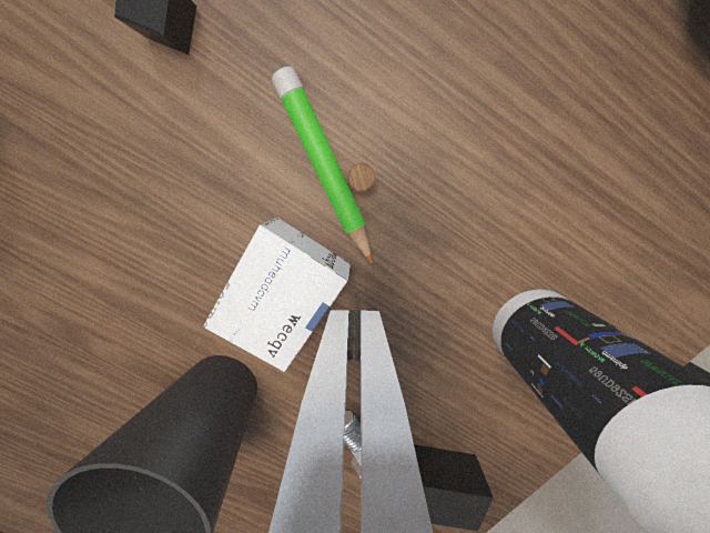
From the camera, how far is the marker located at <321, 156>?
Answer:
18.8cm
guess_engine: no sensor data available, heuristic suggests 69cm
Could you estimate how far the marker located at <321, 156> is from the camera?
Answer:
18.8cm
